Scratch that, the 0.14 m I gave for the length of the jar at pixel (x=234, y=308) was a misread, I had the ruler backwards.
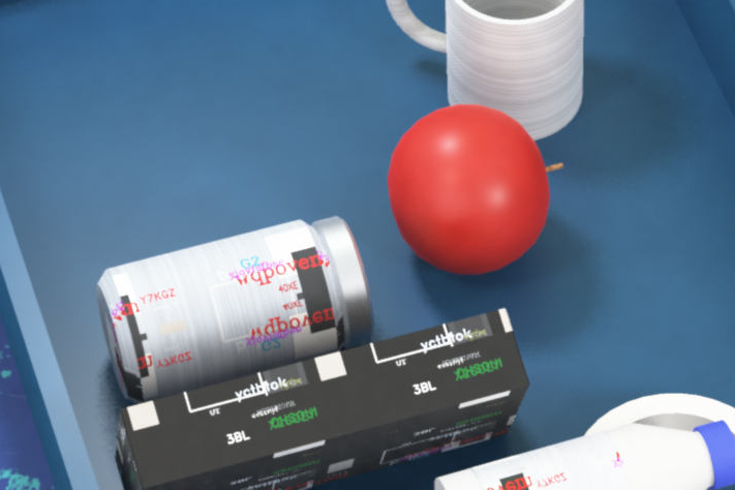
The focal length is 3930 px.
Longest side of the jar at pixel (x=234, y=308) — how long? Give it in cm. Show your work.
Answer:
Distance from the camera ≈ 187.0 cm
Edge pixels: (106, 341), (364, 274)
Apparent size = sqrt((364 - 106)^2 + (341 - 274)^2) = 267 px
Real size = distance from the camera * apparent size / focal length = 187.0 * 267 / 3930 = 12.7 cm
